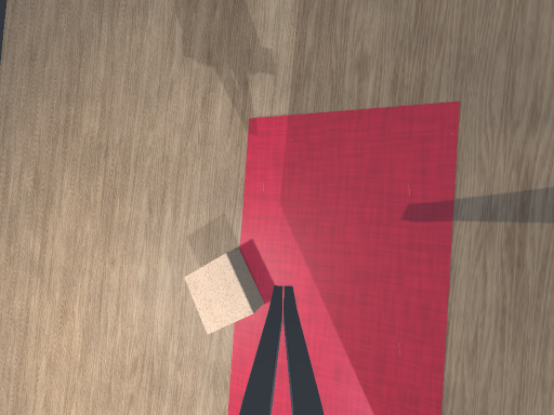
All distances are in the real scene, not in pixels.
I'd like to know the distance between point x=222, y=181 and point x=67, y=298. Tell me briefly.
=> Roughly 386 mm.
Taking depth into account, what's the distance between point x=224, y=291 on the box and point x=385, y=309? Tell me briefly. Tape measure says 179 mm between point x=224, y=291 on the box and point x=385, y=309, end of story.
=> Straight line: 179 mm.
